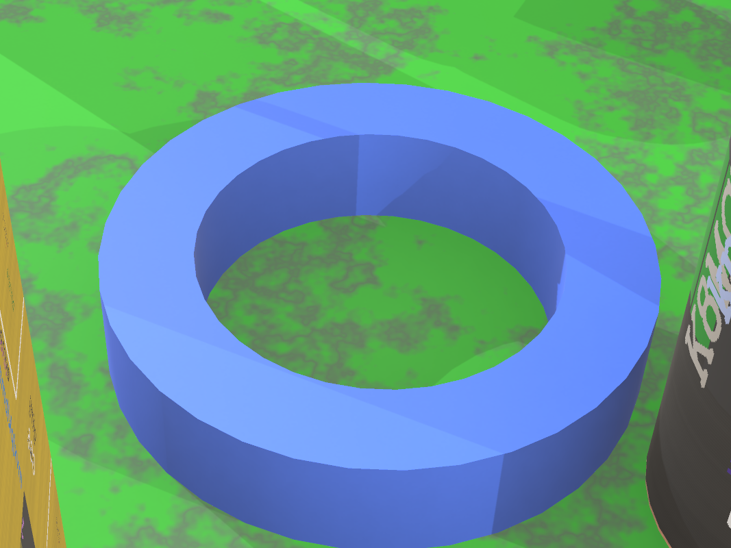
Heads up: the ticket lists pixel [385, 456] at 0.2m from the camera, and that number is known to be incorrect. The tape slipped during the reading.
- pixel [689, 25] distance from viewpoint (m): 0.411
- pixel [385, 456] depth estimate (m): 0.267
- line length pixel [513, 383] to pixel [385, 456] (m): 0.03
